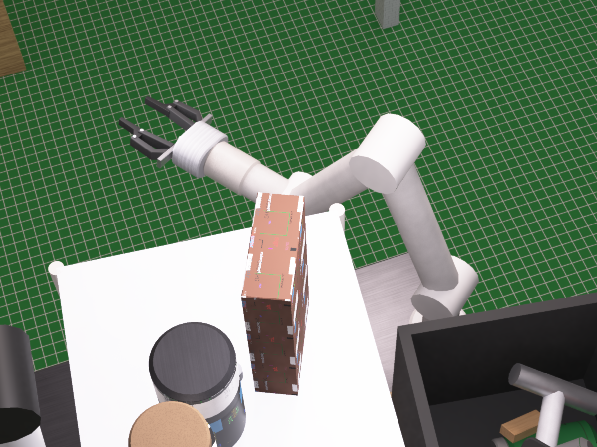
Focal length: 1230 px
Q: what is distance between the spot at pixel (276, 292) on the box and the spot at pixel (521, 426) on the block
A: Approx. 25.5 in.
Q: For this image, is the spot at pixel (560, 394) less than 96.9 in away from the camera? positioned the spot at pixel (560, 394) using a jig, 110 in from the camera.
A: Nope.
